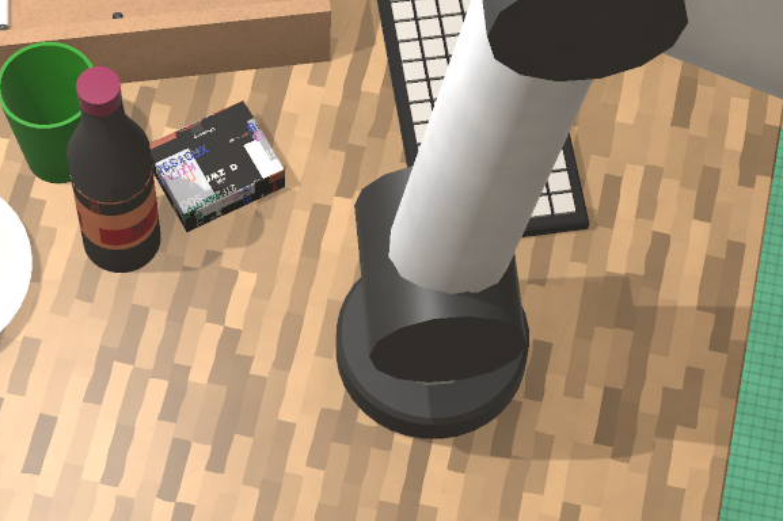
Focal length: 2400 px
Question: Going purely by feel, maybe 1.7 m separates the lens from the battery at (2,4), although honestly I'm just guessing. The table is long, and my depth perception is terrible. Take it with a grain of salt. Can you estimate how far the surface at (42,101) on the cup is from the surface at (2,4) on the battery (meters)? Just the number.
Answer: 0.12

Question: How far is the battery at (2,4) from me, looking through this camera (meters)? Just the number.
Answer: 1.93

